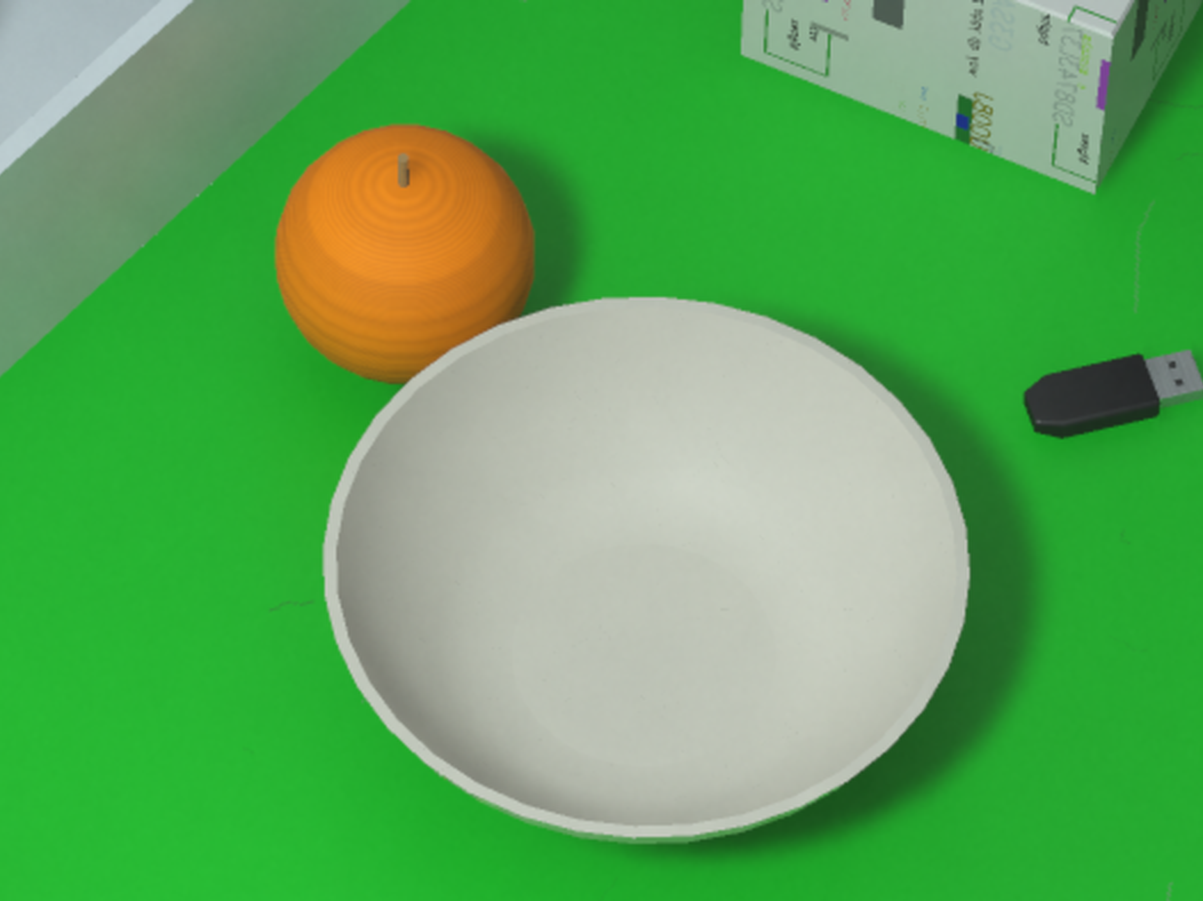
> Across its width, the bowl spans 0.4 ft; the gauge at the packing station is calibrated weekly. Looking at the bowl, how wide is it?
0.4 ft.
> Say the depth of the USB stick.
4.7 ft.
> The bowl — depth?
4.7 ft.
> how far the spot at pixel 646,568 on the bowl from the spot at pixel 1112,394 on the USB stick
0.3 ft.
